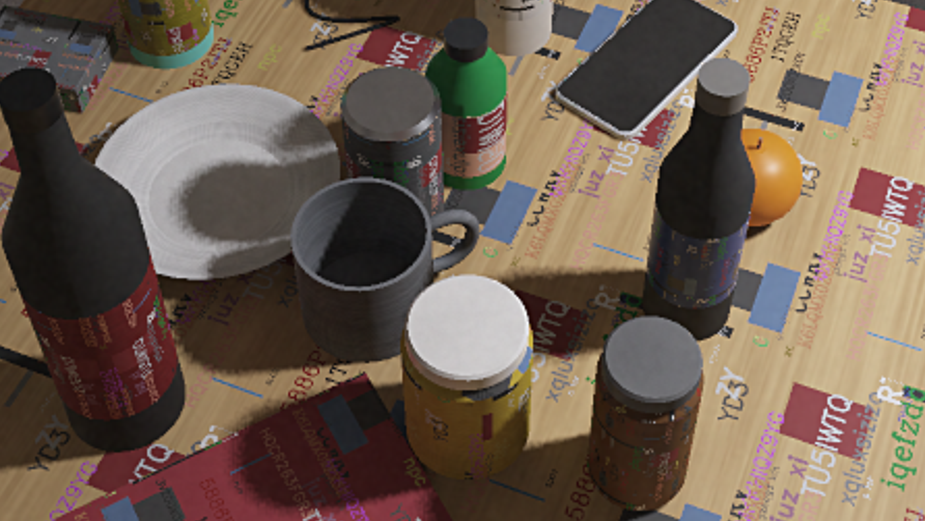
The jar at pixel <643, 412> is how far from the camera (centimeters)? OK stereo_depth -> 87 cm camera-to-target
87 cm.
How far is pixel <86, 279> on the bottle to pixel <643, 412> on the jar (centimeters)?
31.6 cm.
